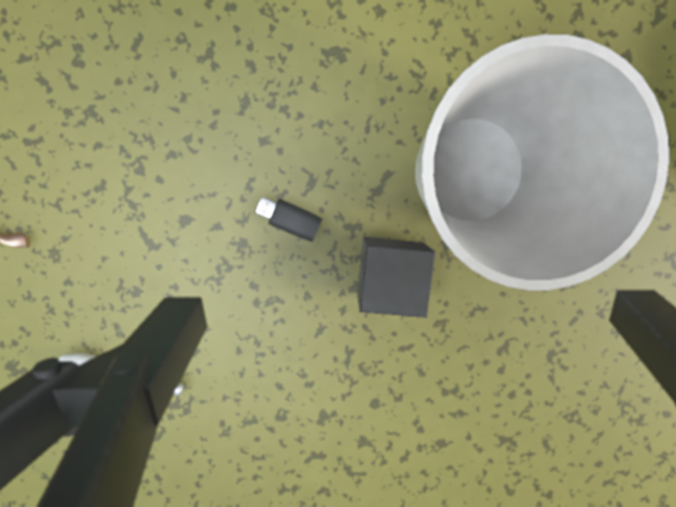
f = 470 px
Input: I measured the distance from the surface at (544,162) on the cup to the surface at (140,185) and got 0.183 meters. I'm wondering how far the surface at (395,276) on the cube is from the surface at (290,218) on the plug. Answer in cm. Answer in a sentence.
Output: It comes to 5.6 centimetres.
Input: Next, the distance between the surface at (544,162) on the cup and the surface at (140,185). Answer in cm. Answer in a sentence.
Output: It comes to 18.3 centimetres.
